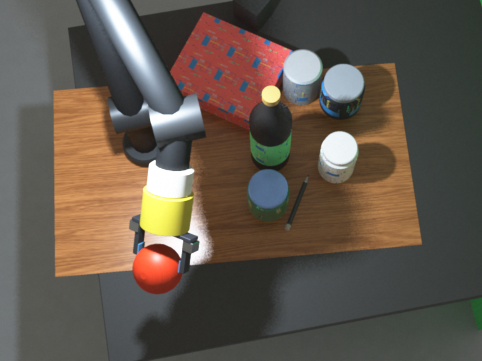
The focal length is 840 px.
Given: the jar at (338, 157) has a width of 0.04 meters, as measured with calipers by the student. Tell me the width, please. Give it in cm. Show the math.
Real size = 4.0 cm (your figure)
Answer: 4.0 cm
